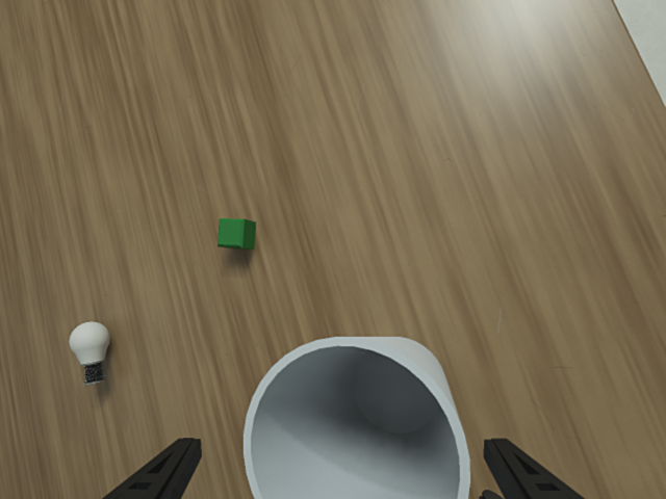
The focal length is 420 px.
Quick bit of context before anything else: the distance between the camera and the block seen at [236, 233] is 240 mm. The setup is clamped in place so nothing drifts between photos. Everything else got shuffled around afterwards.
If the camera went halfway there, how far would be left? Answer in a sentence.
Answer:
That comes to 120 mm.
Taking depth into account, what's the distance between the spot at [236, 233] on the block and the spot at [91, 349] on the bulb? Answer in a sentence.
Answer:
Measured in 3D, the distance from the spot at [236, 233] on the block to the spot at [91, 349] on the bulb is 123 mm.
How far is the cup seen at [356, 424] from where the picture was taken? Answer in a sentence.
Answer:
Seen from the camera, the cup seen at [356, 424] lies at a depth of 211 mm.
